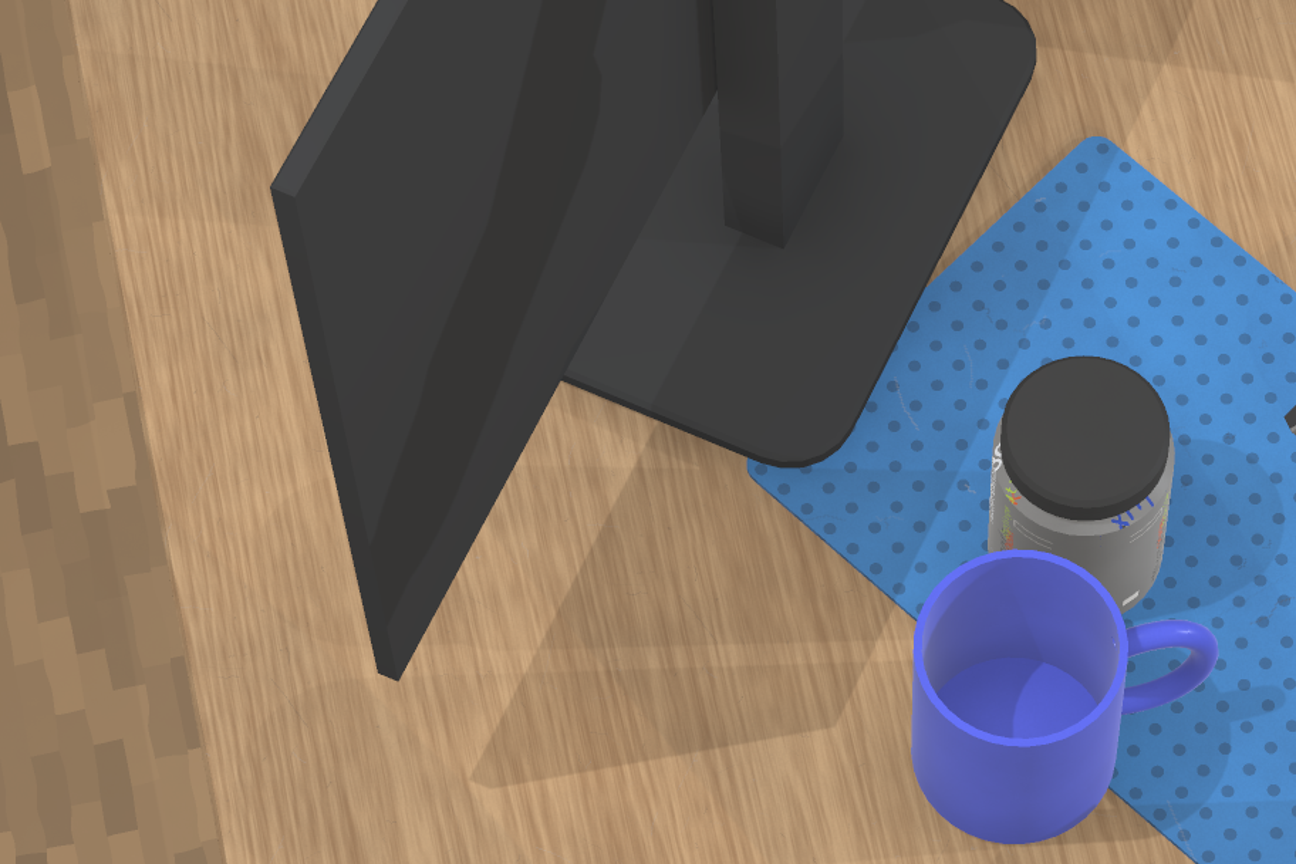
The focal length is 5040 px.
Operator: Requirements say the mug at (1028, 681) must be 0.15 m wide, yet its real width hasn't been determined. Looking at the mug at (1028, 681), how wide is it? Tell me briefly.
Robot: 0.09 m, roughly.
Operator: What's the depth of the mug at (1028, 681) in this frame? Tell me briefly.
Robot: I'd say 1.86 m.
